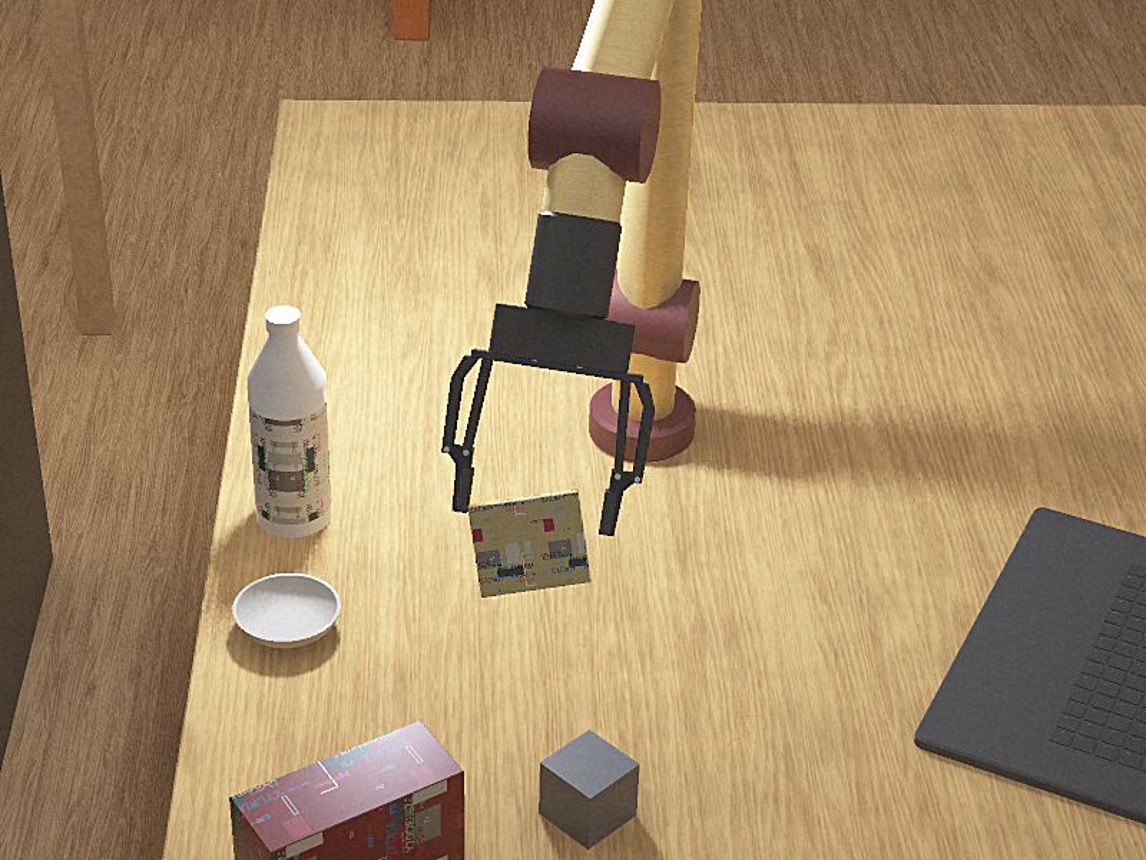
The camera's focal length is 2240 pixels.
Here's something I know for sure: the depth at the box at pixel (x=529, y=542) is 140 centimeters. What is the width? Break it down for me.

Depth = 140.0 cm (from the question)
Edge pixels: (475, 551), (583, 535)
Apparent span = sqrt((583 - 475)**2 + (551 - 535)**2) = 109 px
Physical span = depth * apparent span / focal length = 140.0 * 109 / 2240 = 6.8 cm
